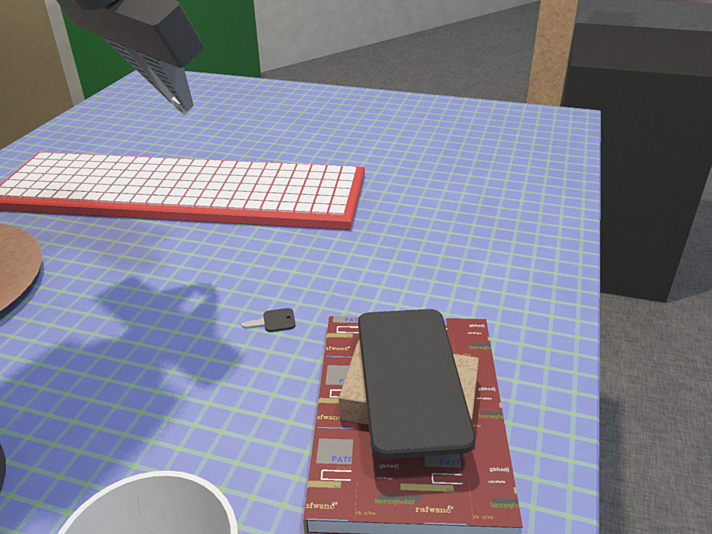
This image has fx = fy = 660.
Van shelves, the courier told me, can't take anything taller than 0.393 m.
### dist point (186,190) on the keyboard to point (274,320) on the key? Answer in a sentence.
Measured in 3D, the distance from point (186,190) on the keyboard to point (274,320) on the key is 0.254 m.

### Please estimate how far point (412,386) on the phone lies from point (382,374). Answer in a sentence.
Measured point to point, point (412,386) on the phone and point (382,374) are 0.024 m apart.

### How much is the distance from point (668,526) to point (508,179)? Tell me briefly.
Straight-line distance, point (668,526) to point (508,179): 0.727 m.

